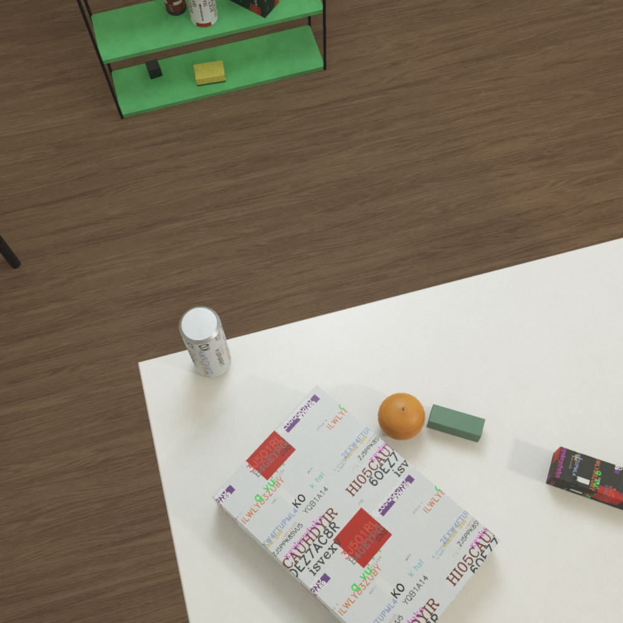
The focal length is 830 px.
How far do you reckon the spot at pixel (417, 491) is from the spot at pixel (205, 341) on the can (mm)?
325 mm

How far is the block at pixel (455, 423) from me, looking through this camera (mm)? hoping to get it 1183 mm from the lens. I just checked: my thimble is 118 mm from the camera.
1094 mm

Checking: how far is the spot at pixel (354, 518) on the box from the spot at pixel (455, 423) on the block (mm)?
190 mm

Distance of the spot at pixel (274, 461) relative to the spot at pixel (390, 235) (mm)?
1272 mm

